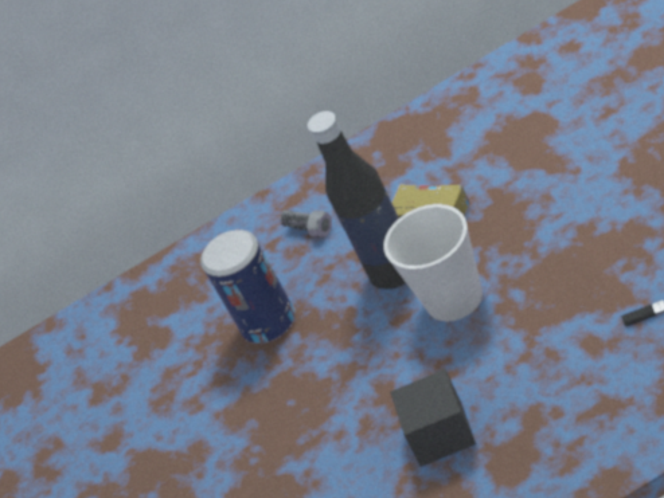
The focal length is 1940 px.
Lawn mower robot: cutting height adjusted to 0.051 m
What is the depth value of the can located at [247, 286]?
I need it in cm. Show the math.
True size ≈ 6.4 cm
Opposite edges: (222, 301), (274, 272)
Size in pixels = sqrt((274 - 222)^2 + (301 - 272)^2) = 60 px
Depth = focal length * true size / size in pixels = 1940 * 6.4 / 60 = 206.9 cm
